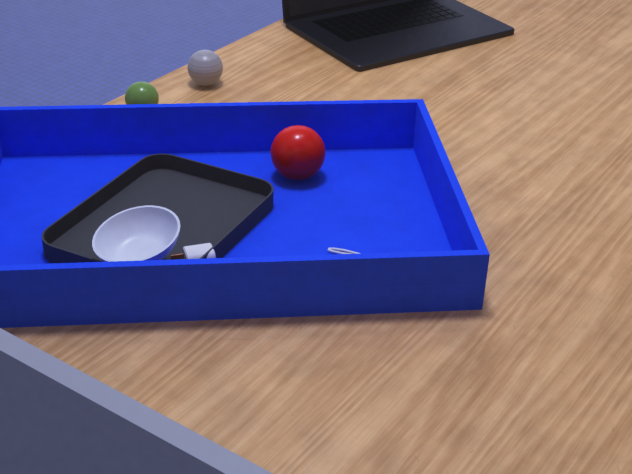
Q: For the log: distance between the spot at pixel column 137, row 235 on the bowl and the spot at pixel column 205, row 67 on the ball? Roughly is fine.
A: About 49 cm.
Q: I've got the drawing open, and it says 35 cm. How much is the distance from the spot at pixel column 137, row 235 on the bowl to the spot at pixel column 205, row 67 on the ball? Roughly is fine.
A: 35 cm.
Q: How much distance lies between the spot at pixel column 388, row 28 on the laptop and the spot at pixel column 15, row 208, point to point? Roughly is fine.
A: About 59 cm.
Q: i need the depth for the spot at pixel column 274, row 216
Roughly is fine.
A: About 95 cm.
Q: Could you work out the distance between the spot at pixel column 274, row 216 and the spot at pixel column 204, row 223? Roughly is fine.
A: About 7 cm.
